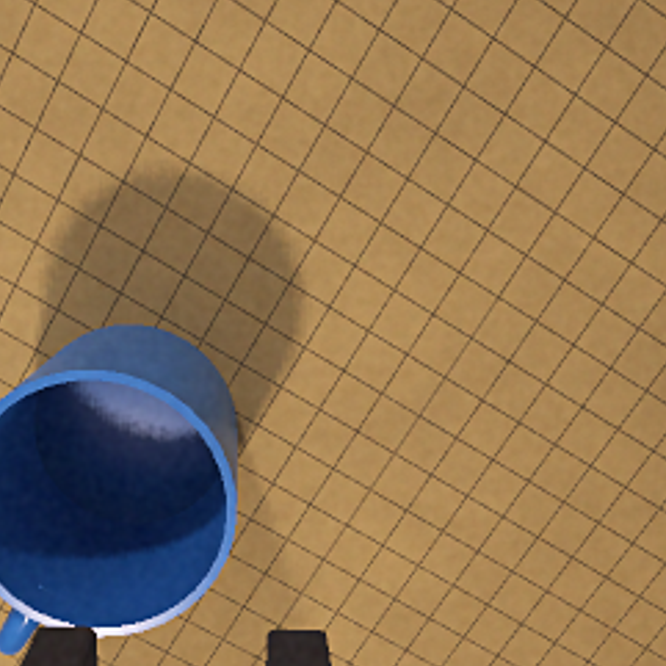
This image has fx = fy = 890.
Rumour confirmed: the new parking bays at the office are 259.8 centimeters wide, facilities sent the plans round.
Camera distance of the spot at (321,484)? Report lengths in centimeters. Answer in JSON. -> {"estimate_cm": 37.3}
